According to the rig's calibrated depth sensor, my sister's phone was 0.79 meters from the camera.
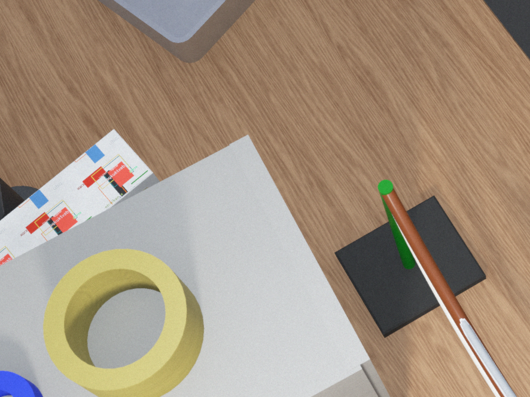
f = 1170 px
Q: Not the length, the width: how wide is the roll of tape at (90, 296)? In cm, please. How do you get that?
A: Distance: about 86.5 cm
Edges: (67, 272), (179, 383)
Apparent span = sqrt((179 - 67)^2 + (383 - 272)^2) = 158 px
Actual span = distance * apparent span / focal length = 86.5 * 158 / 1170 = 11.7 cm
